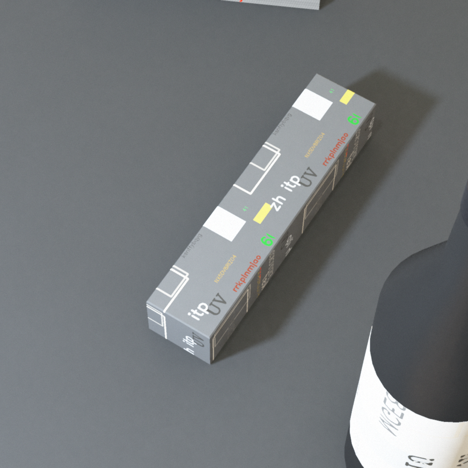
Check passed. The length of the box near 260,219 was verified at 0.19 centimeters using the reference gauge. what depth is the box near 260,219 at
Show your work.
0.19 centimeters can't be right, so I'll go by the picture.
Real span: about 19.8 cm
Edge pixels: (172, 341), (348, 90)
Span in the image = sqrt((348 - 172)^2 + (341 - 90)^2) = 307 px
Focal length: about 1350 px
Distance from the camera = focal length * real span / span in the image = 1350 * 19.8 / 307 = 87.1 cm
